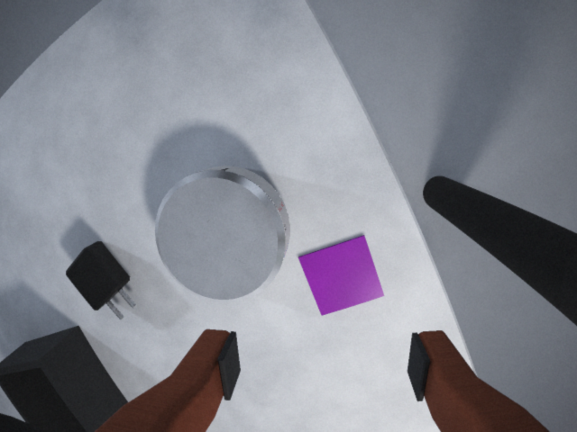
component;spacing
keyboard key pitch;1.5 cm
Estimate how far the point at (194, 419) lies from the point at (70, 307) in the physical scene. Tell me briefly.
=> 27.4 cm or so.
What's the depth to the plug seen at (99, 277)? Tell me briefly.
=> Looks like 24.1 cm.
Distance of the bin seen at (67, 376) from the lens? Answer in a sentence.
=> It's about 24.7 cm away.
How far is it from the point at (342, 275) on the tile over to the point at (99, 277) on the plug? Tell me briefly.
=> Roughly 17.8 cm in a straight line.
